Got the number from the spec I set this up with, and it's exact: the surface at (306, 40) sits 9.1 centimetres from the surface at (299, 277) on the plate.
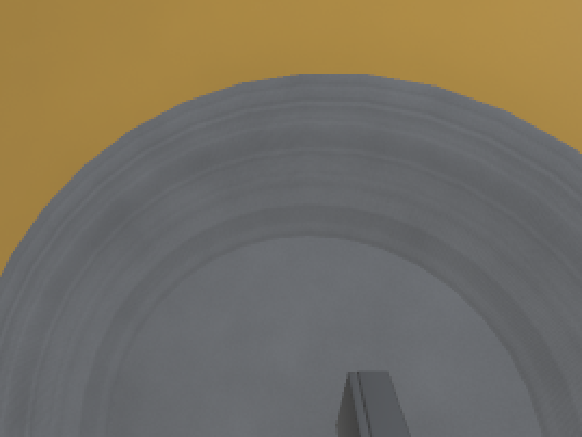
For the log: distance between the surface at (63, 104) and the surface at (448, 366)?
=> about 18.2 centimetres
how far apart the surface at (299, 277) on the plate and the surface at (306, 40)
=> 9.1 centimetres
